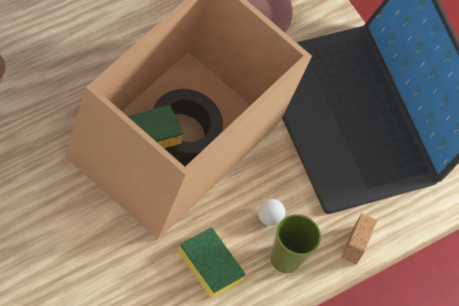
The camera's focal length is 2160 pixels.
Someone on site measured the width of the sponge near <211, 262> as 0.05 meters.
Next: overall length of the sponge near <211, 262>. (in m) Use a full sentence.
The true length of the sponge near <211, 262>, not its pixel size, is 0.08 meters.
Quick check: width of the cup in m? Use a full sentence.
The true width of the cup is 0.07 meters.
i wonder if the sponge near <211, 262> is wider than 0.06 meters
No.
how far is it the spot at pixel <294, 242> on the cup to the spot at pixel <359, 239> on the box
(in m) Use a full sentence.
The straight-line distance between the spot at pixel <294, 242> on the cup and the spot at pixel <359, 239> on the box is 0.08 meters.
